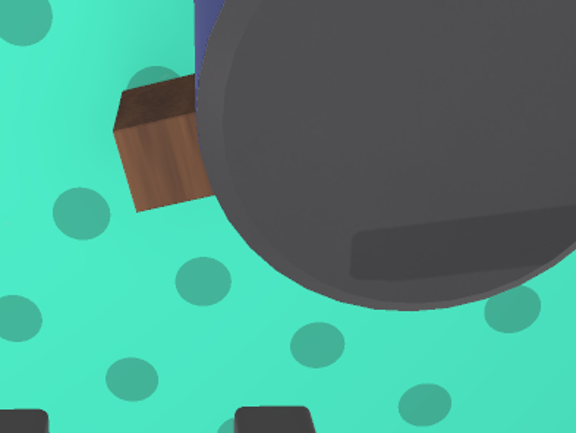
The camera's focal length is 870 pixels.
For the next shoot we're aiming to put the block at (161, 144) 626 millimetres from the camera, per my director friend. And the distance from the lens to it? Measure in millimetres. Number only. 215
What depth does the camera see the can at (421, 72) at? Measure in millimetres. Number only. 136
